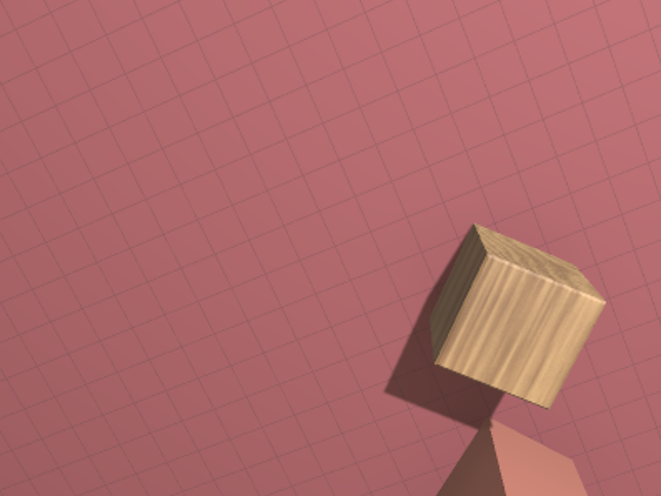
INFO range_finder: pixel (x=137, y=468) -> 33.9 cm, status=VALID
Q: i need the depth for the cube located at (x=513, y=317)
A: 24.4 cm
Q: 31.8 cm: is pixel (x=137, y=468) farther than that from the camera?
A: yes
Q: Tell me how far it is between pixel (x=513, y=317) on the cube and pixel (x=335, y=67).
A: 12.7 cm
